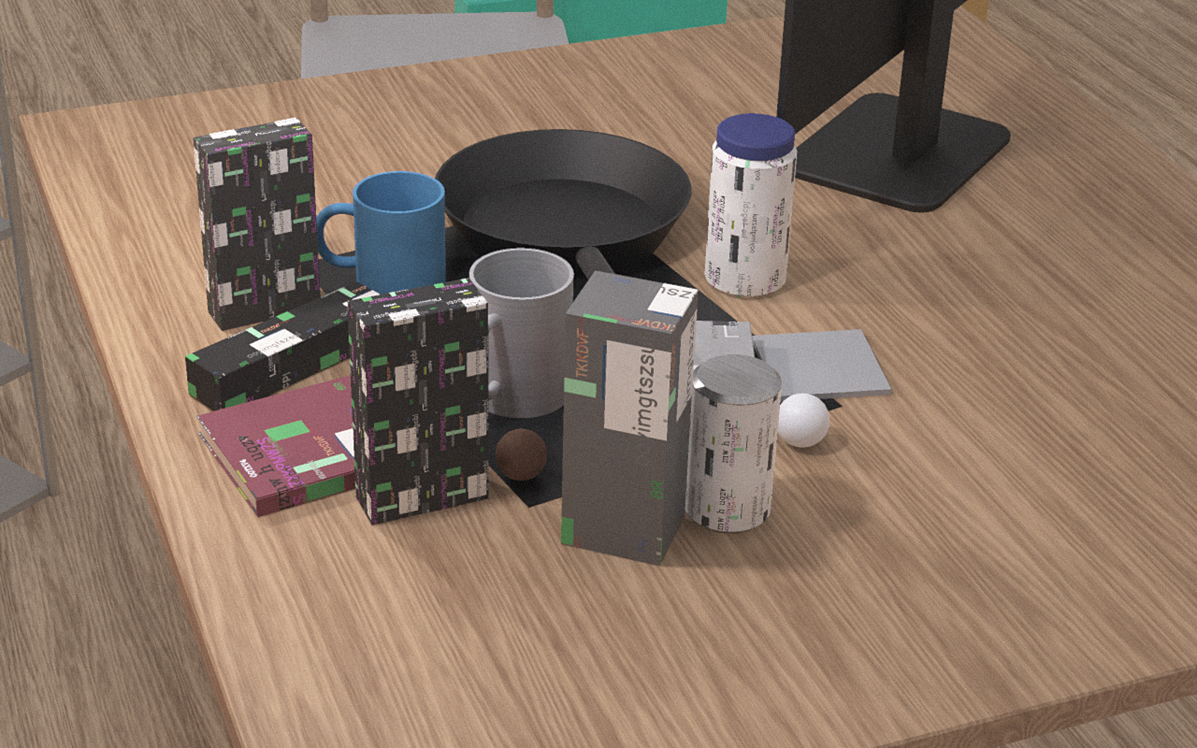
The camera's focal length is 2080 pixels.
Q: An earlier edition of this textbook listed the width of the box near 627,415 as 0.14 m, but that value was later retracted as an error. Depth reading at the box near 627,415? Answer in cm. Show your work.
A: Actual size ≈ 9.3 cm
Opposite edges: (563, 414), (689, 422)
Size in the image = sqrt((689 - 563)^2 + (422 - 414)^2) = 126 px
Depth = focal length * actual size / size in the image = 2080 * 9.3 / 126 = 153.5 cm
